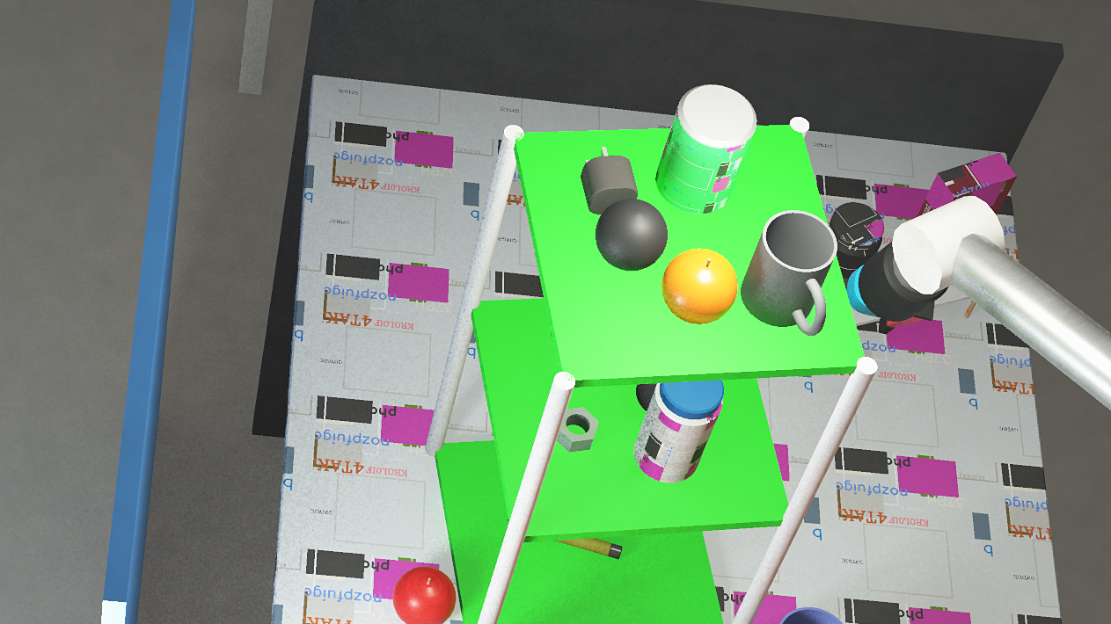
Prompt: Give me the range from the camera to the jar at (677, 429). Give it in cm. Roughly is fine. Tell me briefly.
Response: 256 centimeters from the camera.

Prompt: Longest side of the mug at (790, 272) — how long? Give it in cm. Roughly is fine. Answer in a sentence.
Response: I'd say 11 centimeters.

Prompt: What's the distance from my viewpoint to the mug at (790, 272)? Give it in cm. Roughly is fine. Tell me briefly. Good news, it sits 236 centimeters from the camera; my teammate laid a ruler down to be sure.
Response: Depth: 236 centimeters.

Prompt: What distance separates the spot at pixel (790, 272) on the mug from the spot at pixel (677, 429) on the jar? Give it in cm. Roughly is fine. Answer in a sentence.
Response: I get 27 centimeters.

